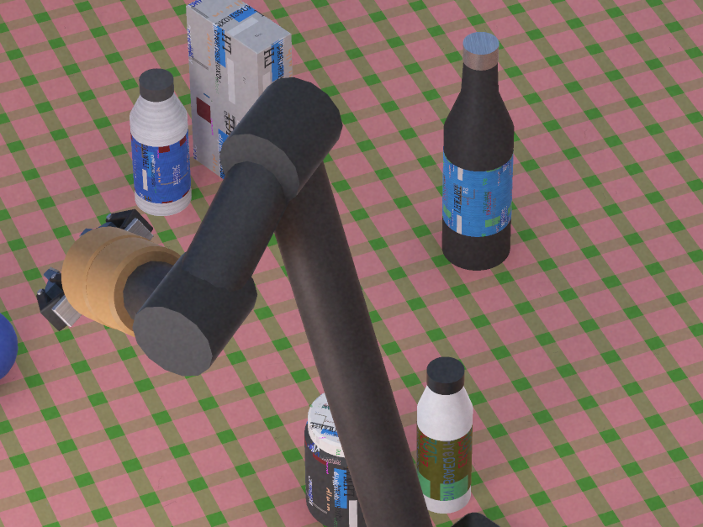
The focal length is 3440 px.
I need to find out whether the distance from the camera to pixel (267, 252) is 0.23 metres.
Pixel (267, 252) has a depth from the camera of 3.01 metres.
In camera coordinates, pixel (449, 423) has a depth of 2.72 metres.
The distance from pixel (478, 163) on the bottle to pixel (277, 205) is 0.64 metres.
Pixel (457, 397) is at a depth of 2.71 metres.
